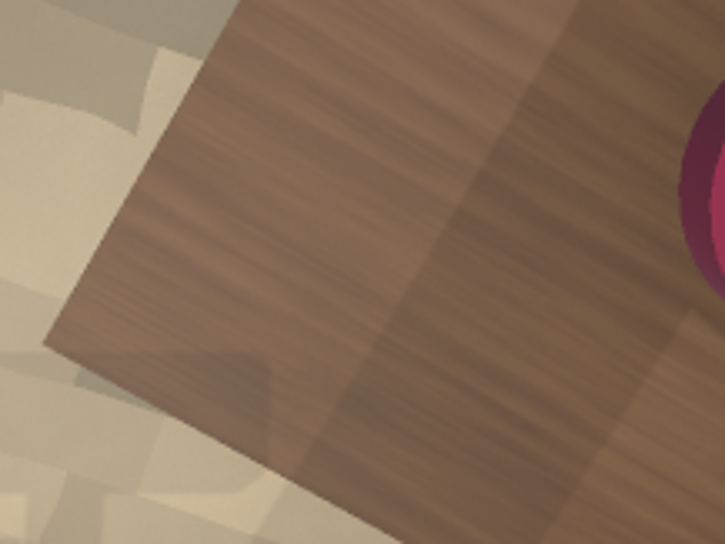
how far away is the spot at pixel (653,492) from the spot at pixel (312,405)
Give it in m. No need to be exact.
Approximately 0.07 m.
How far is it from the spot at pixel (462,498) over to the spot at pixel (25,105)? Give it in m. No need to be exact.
approx 0.12 m
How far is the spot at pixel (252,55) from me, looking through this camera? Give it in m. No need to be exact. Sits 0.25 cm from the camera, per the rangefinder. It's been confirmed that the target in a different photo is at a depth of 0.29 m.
I think there's been a mix-up: it looks like 0.25 m, not 0.25 cm.
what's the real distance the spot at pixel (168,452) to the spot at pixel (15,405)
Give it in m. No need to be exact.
~0.03 m
